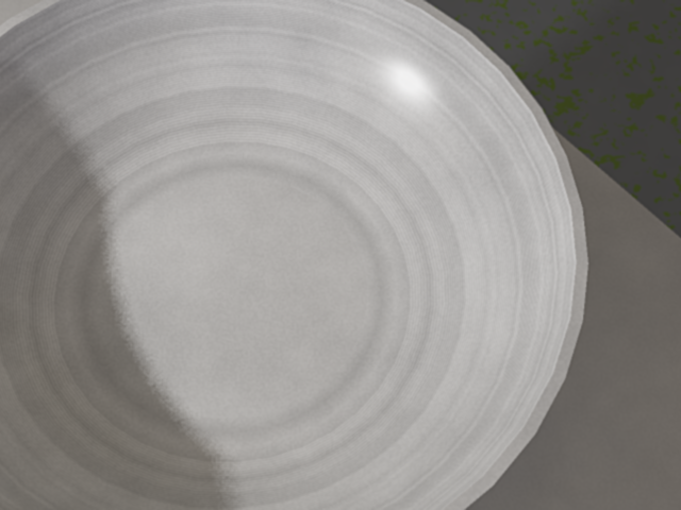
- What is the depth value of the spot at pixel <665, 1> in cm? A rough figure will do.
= 103
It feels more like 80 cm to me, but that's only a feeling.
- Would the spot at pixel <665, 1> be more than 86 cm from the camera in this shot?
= Yes.
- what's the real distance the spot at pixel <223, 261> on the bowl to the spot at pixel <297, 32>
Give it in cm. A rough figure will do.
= 7
